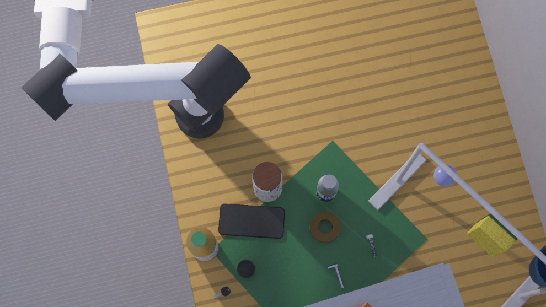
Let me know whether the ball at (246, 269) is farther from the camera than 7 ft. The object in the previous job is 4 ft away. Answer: Nope
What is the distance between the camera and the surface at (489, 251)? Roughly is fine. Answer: The surface at (489, 251) sits about 5 ft away.
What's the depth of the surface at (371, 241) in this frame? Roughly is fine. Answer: About 6 ft from the camera.
